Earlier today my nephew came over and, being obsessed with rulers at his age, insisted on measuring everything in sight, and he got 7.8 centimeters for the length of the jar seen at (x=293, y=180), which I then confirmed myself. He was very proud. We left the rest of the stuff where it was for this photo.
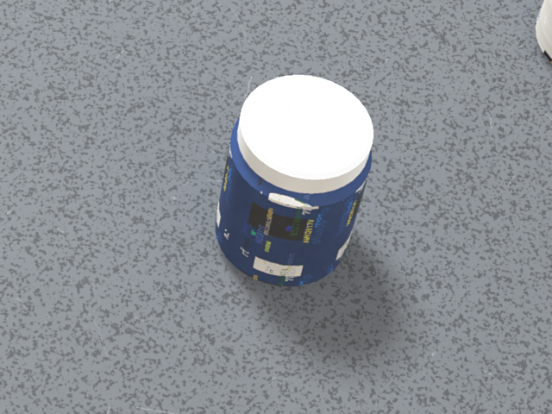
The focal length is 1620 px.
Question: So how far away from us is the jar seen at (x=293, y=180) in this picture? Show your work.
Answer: Real size = 7.8 cm (from the question)
Endpoints: (274, 284), (315, 77)
Size in pixels = sqrt((315 - 274)^2 + (284 - 77)^2) = 211 px
Distance = focal length * real size / size in pixels = 1620 * 7.8 / 211 = 59.9 cm
